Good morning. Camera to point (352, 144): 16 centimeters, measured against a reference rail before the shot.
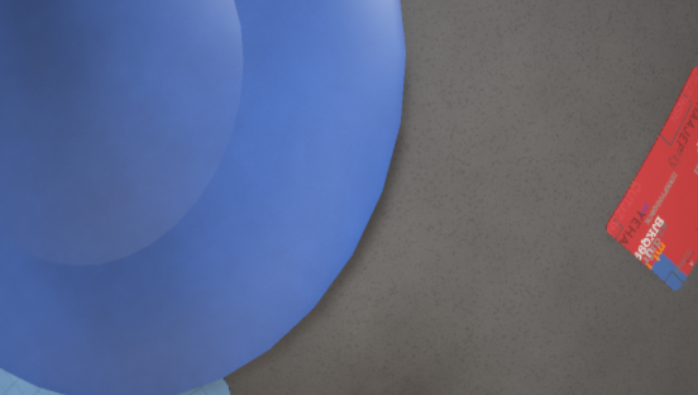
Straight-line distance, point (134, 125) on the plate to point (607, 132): 18.9 centimeters.
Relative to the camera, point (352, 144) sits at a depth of 16 centimeters.
